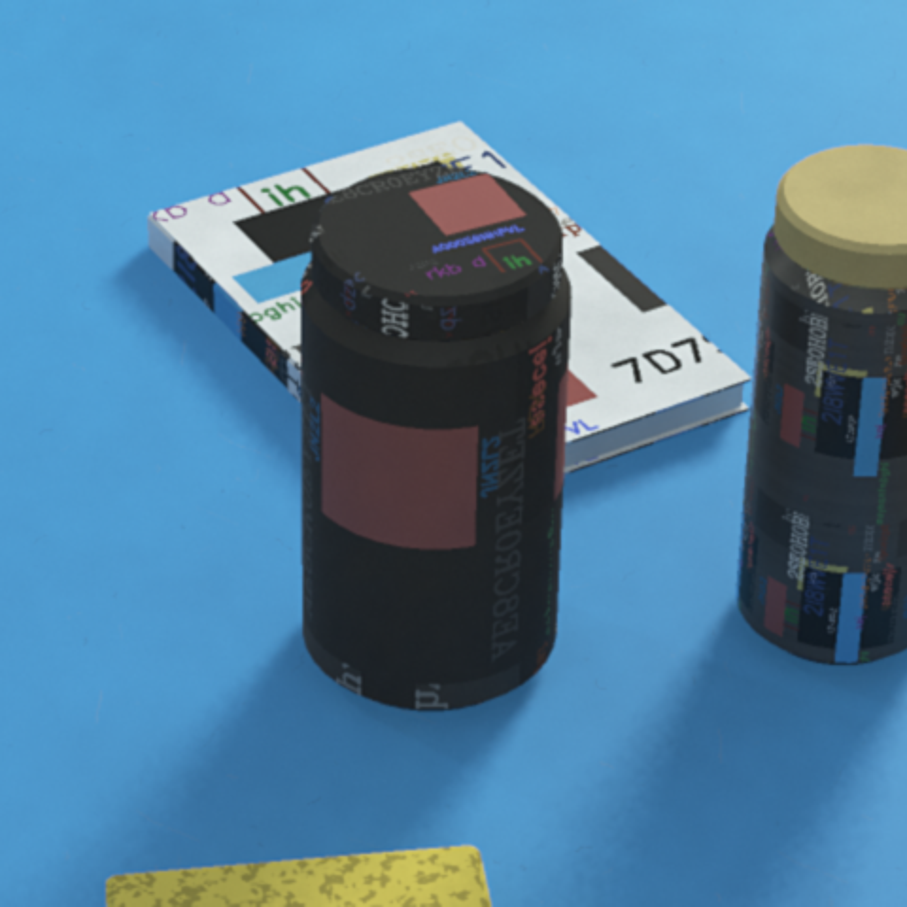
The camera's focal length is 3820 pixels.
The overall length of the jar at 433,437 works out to 158 mm.
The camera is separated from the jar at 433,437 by 1055 mm.
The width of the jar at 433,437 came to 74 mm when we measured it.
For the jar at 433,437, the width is 74 mm.
